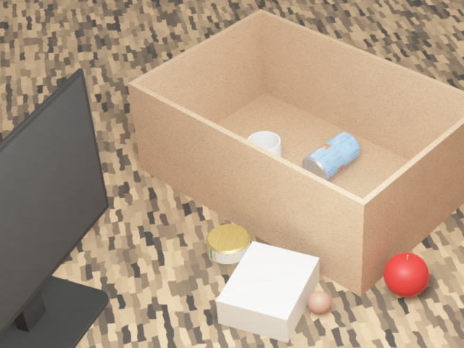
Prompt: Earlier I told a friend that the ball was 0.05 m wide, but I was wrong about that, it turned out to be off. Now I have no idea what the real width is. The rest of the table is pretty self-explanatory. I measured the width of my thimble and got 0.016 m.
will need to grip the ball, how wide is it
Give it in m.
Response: 0.04 m

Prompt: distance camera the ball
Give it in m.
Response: 1.62 m

